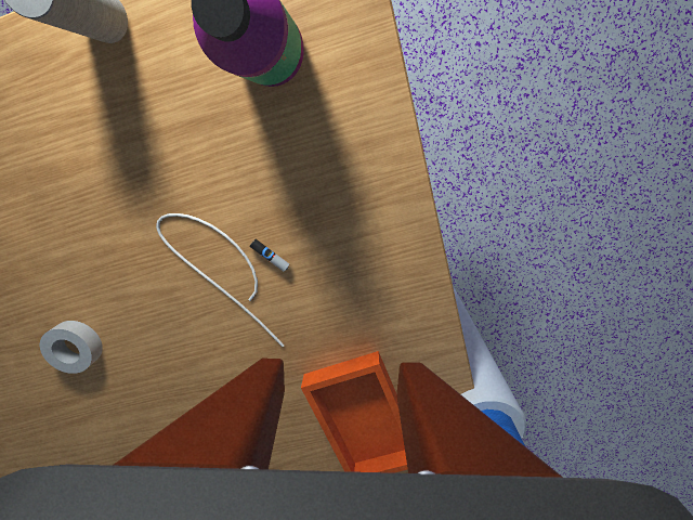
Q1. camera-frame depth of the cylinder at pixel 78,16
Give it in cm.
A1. about 27.4 cm

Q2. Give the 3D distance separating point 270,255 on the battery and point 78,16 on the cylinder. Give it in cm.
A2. about 23.7 cm

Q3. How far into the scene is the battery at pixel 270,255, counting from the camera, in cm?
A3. about 38.3 cm

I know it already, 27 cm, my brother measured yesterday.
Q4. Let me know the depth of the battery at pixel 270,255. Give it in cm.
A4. 27 cm

